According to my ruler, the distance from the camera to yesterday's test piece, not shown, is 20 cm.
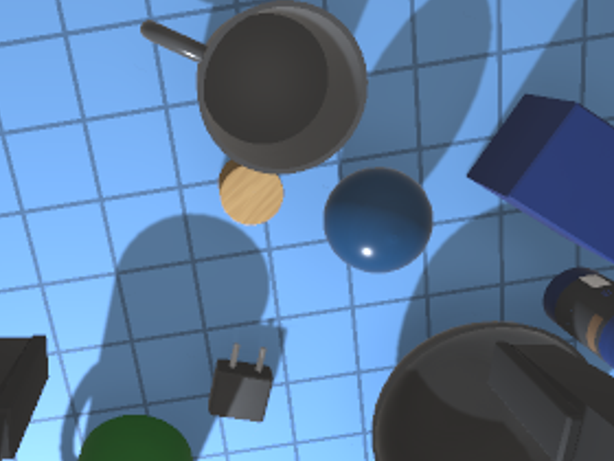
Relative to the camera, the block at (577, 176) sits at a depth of 37 cm.
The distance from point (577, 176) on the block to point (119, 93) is 27.5 cm.
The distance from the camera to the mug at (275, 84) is 37.2 cm.
